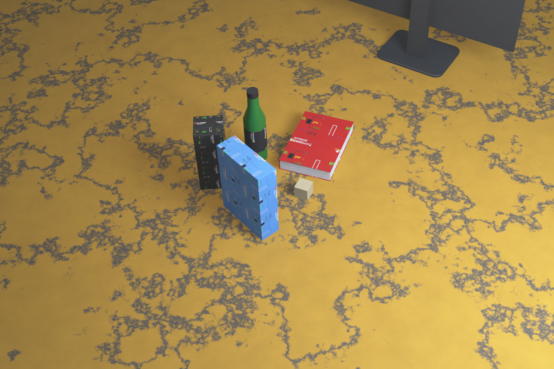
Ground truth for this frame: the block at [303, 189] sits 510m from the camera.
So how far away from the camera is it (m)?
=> About 2.05m, going by the photo. Is 510m a typo?
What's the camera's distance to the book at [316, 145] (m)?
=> It's about 2.17m away.
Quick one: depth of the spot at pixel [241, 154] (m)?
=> Close to 1.89m.
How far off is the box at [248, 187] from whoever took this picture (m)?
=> Roughly 1.89m.
